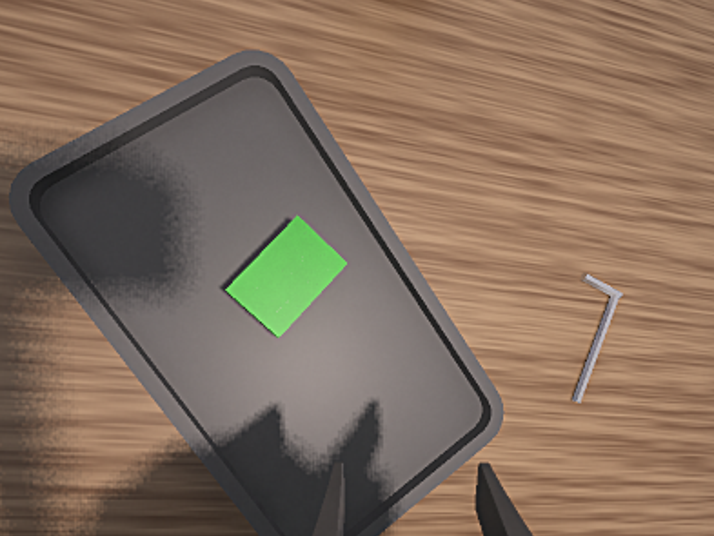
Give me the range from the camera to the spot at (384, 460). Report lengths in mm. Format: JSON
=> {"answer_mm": 215}
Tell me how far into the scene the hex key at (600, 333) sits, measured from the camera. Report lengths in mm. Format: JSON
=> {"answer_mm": 254}
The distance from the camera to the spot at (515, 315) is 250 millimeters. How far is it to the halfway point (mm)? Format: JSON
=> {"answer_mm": 125}
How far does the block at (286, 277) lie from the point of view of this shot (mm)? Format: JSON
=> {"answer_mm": 200}
